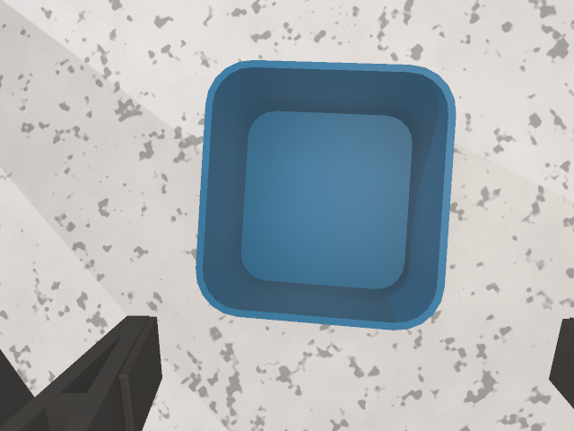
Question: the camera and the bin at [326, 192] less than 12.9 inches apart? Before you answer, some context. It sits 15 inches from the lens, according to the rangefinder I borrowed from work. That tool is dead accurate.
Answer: nope

